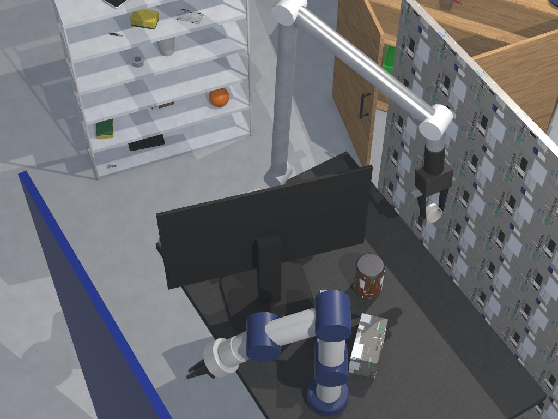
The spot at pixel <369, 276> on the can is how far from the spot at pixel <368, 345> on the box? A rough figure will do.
0.2 metres.
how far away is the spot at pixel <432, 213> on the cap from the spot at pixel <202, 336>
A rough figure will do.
1.4 metres.
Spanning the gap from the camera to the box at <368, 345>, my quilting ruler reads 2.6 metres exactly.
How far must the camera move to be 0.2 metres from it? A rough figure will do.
2.4 metres.
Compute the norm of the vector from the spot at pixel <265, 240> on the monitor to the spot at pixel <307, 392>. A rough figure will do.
0.4 metres.
